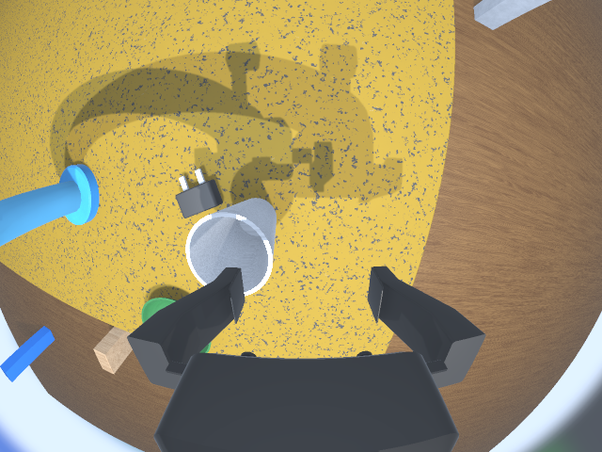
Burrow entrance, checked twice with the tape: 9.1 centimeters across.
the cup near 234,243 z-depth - 24 centimeters
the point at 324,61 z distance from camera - 23 centimeters
